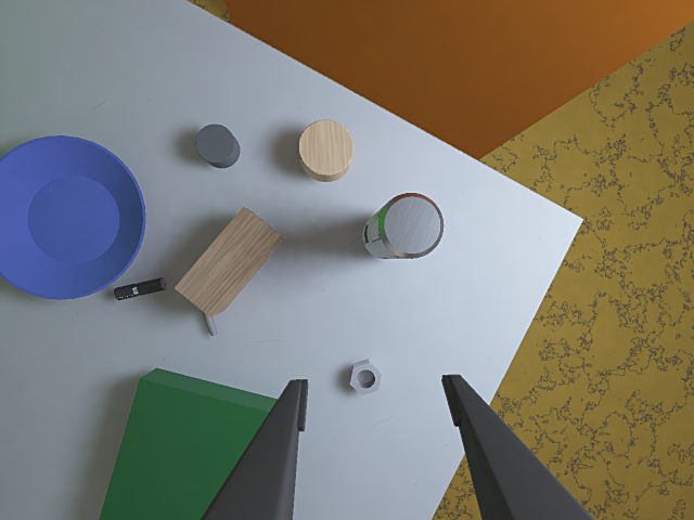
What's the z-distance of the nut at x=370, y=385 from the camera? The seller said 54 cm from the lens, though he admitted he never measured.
41.6 cm.
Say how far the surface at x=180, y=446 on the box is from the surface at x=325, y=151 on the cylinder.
33.6 cm.
